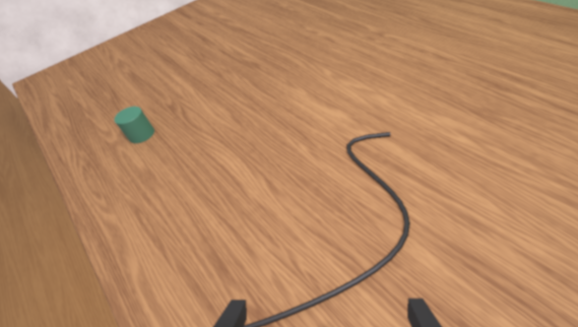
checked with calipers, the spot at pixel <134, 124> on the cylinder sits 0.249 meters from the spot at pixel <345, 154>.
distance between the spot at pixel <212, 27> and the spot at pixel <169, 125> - 0.257 meters
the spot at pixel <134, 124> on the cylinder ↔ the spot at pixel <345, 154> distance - 0.249 meters
